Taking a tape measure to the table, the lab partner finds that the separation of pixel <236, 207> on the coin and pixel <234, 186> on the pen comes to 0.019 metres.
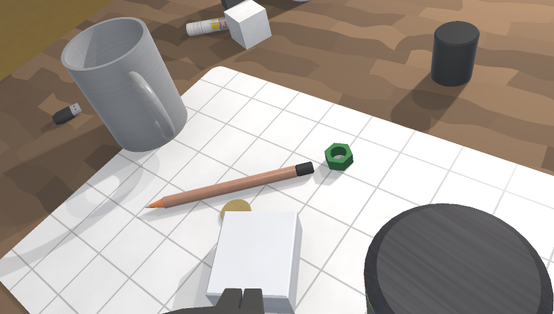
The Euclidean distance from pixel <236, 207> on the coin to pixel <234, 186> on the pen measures 0.019 metres.
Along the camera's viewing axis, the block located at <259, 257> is 0.301 metres out.
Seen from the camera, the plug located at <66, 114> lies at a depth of 0.497 metres.
